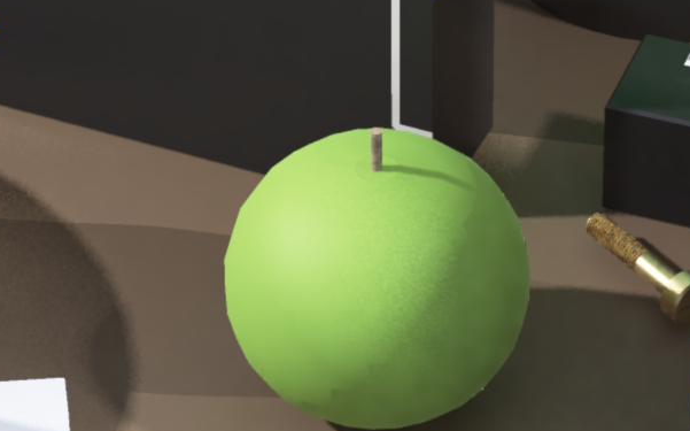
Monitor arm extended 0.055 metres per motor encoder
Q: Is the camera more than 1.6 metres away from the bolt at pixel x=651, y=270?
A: No
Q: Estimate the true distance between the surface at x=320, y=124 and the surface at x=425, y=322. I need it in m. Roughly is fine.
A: 0.1 metres
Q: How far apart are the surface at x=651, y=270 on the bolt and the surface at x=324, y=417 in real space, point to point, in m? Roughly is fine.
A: 0.1 metres
